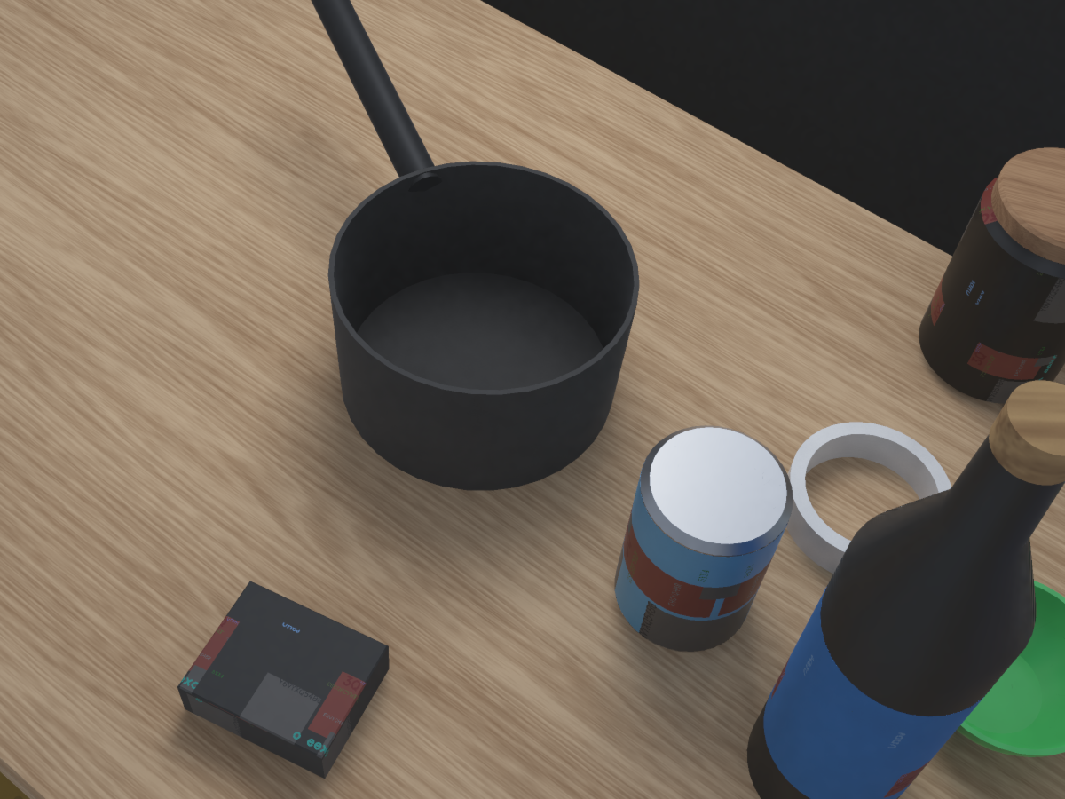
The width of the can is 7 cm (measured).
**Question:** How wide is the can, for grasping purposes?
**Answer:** The true width of the can is 7 cm.

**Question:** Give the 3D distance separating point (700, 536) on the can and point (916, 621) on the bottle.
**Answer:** The distance from point (700, 536) on the can to point (916, 621) on the bottle is 14 cm.

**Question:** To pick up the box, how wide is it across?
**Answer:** Edge to edge, the box spans 8.3 cm.

